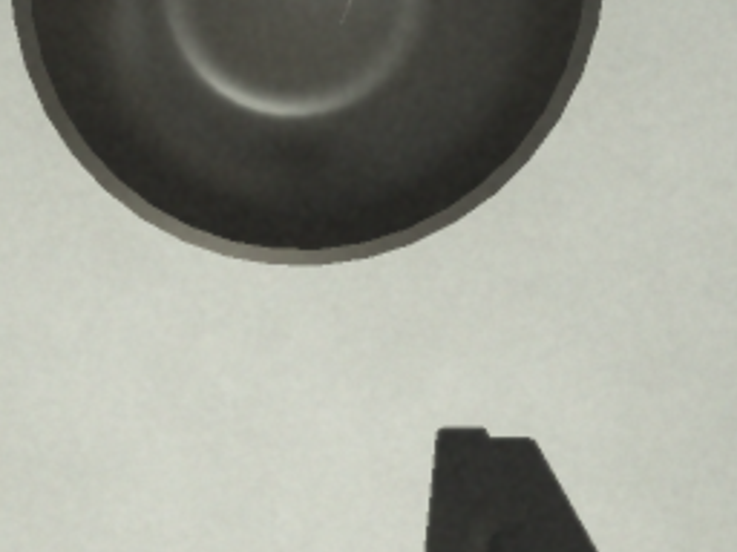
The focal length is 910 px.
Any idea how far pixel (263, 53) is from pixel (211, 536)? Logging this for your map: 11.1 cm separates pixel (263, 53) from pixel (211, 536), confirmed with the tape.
I get 11.1 cm.
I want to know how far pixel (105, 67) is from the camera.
Depth: 14.9 cm.
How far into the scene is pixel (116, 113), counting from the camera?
15.1 cm from the camera.
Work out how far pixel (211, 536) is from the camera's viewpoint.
Depth: 20.9 cm.
